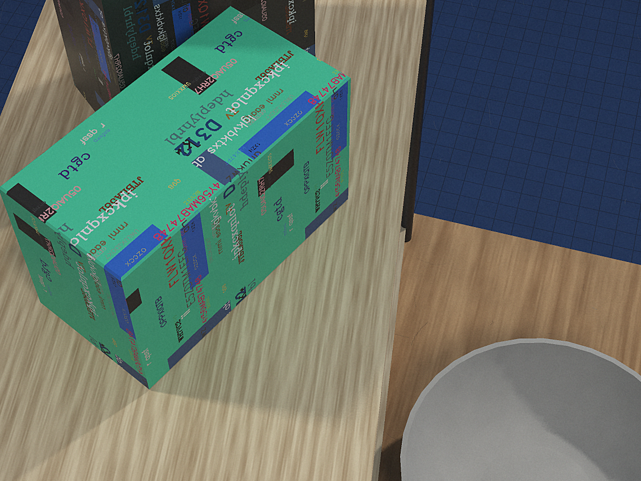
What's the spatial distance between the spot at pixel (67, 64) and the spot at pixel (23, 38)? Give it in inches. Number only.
61.7

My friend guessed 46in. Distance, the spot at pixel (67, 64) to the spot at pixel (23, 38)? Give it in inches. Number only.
61.7

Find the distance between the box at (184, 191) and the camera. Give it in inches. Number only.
16

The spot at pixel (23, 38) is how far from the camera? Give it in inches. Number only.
80.2

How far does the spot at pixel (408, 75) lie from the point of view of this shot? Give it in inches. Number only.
21.4

